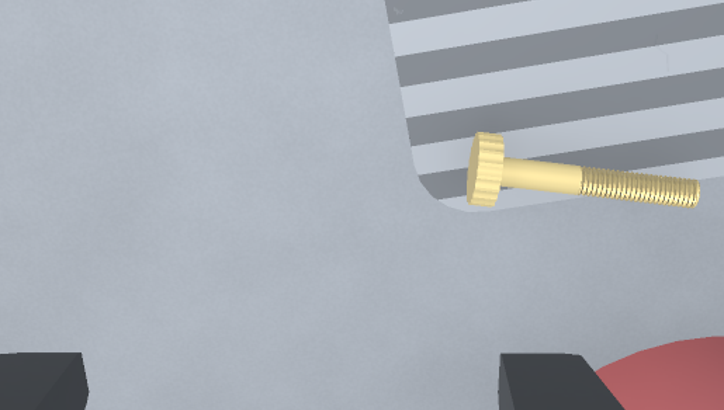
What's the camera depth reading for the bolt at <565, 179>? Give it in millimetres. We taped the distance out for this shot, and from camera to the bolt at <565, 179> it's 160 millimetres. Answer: 160
